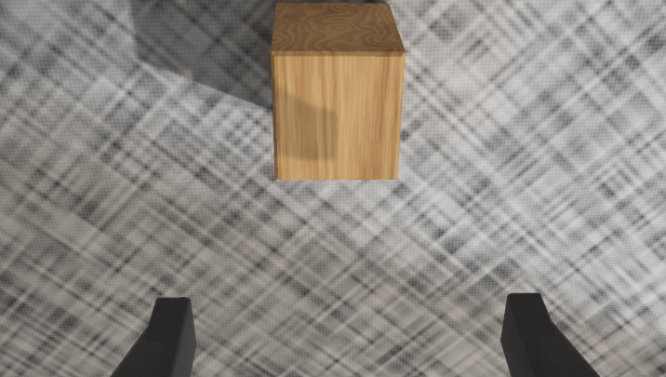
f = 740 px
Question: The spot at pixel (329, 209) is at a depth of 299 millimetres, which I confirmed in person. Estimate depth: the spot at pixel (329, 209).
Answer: 299 millimetres

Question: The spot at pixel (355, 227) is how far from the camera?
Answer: 304 millimetres

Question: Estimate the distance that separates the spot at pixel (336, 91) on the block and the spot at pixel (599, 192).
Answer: 138 millimetres

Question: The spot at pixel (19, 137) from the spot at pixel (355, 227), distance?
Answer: 134 millimetres

